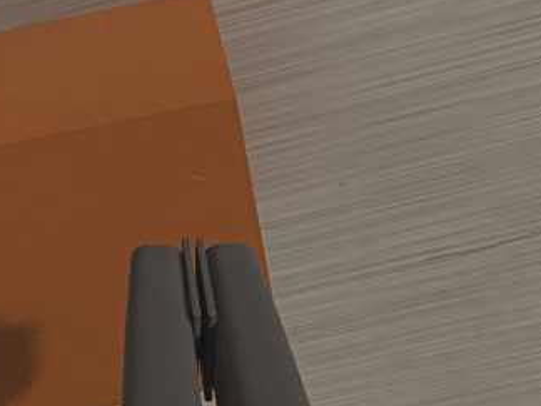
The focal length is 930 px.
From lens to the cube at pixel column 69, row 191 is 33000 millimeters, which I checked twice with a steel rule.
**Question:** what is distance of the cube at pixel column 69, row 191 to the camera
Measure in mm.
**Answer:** About 135 millimeters, going by the photo. Is 33000 millimeters a typo?

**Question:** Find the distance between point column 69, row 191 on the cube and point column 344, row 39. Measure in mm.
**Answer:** 73 millimeters

